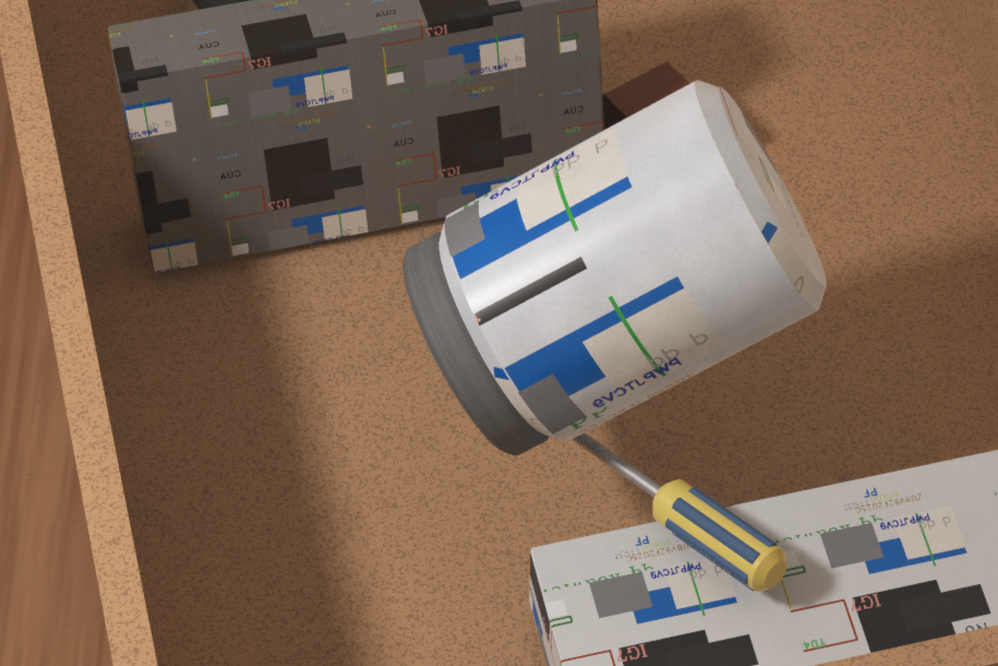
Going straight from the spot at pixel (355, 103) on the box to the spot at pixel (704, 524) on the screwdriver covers 237 millimetres.
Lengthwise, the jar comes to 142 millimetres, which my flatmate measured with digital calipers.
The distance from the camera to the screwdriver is 1092 millimetres.
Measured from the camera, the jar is 1063 millimetres away.
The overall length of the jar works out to 142 millimetres.
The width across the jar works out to 91 millimetres.
